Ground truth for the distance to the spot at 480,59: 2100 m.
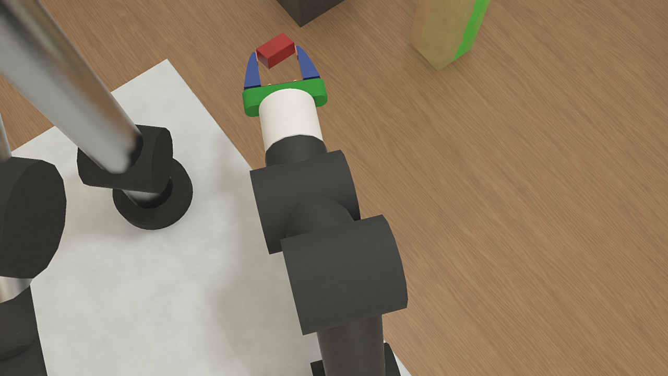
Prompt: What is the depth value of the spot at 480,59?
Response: That 2100 m doesn't fit this picture. I'd estimate 2086 mm.

